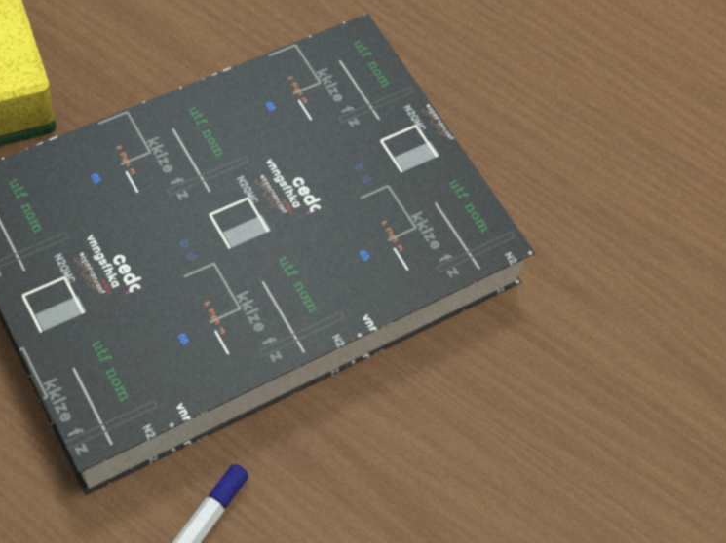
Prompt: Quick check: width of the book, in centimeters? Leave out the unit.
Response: 12.2

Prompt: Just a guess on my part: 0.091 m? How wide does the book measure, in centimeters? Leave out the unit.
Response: 12.2

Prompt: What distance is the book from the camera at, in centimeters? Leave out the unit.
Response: 46.8

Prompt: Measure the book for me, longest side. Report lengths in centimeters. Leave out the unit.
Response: 17.7

